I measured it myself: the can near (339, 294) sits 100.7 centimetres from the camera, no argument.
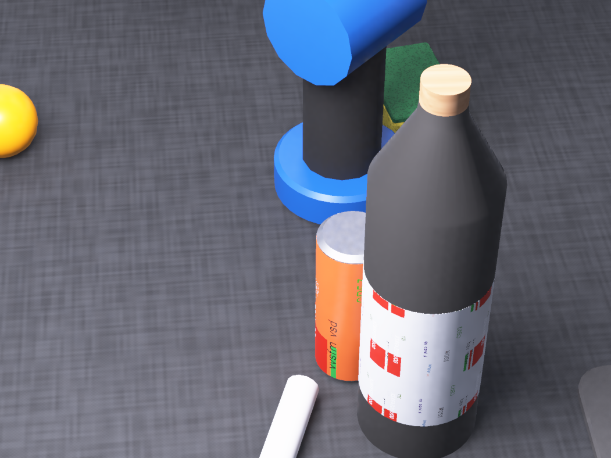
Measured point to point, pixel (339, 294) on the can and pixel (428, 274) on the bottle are 13 centimetres apart.
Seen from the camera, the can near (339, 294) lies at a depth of 100.7 centimetres.
